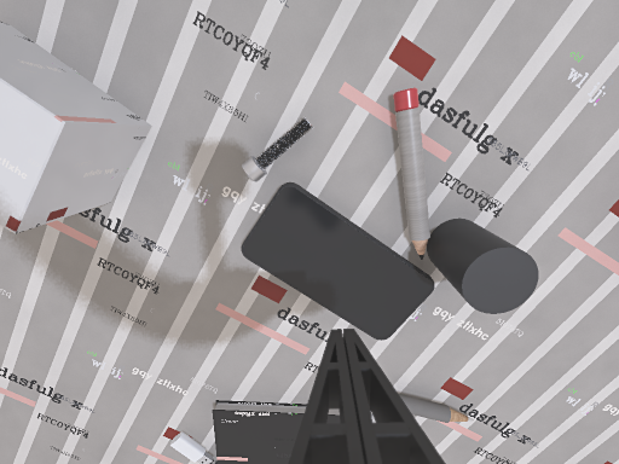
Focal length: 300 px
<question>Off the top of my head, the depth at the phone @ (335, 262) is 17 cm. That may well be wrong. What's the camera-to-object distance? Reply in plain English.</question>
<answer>The phone @ (335, 262) sits about 22.5 cm away.</answer>
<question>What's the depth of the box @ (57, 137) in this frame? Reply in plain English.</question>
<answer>It's about 13.7 cm away.</answer>
